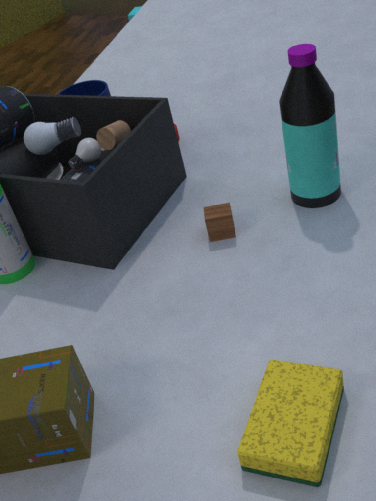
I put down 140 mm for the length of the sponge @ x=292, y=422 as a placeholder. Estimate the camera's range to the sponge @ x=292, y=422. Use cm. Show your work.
True span ~ 10.2 cm
Endpoints: (276, 478), (303, 364)
Apparent span = sqrt((303 - 276)**2 + (478 - 364)**2) = 117 px
Focal length ~ 650 px
Depth = focal length * true span / apparent span = 650 * 10.2 / 117 = 56.7 cm
